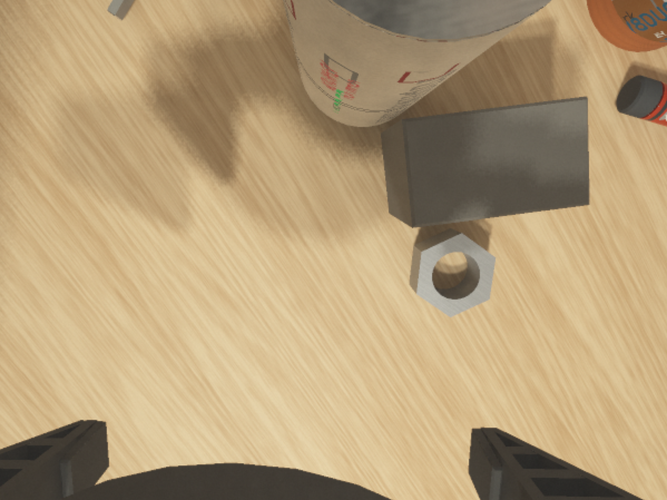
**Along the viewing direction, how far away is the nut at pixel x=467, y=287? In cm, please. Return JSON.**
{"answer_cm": 19.5}

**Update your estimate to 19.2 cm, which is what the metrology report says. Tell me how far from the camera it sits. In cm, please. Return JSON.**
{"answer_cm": 19.2}

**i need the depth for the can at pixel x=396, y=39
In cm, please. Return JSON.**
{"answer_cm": 6.4}

